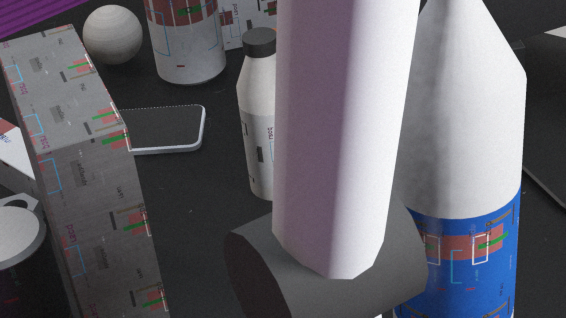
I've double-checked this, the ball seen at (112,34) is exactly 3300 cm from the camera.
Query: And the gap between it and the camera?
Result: Roughly 110.3 cm. The 3300 cm figure must have the wrong number or unit.
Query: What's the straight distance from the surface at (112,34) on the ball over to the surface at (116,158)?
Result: I'd say 46.6 cm.
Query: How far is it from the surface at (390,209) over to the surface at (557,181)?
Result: My estimate is 37 cm.
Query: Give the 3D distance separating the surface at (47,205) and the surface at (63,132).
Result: ~9.1 cm
